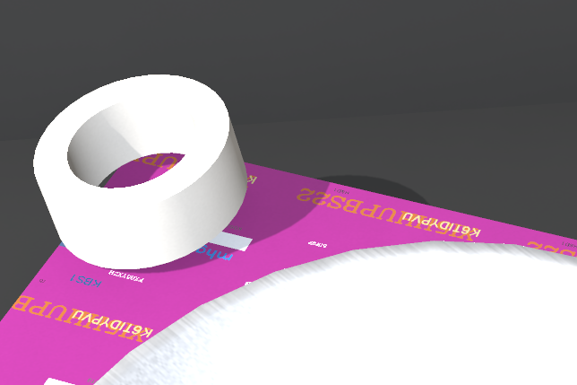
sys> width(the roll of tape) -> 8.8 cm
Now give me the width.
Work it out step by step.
Actual size = 8.8 cm (your figure)
There's nothing to calculate: the width is 8.8 cm.
